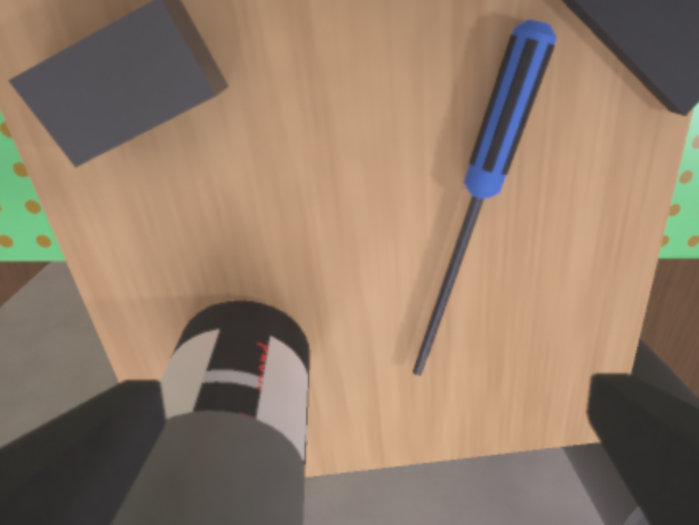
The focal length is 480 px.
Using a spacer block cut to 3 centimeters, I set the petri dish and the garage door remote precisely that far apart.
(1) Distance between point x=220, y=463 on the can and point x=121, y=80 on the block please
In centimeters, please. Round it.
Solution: 11 centimeters.
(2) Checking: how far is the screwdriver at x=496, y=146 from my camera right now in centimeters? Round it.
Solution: 15 centimeters.
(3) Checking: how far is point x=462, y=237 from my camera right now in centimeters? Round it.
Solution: 17 centimeters.
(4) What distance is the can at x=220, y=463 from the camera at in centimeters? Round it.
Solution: 12 centimeters.
